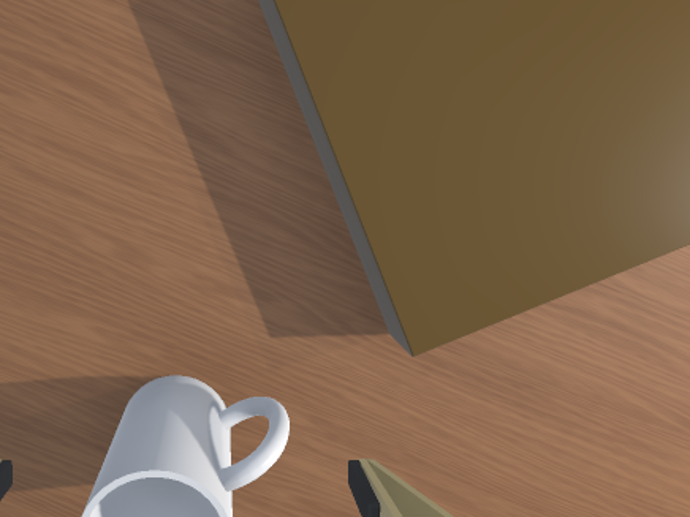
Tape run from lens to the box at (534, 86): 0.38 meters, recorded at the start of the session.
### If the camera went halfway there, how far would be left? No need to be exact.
That would be 0.19 meters.

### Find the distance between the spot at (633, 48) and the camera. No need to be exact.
The camera is 0.39 meters from the spot at (633, 48).

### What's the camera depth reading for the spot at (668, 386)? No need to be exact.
Depth: 0.5 meters.

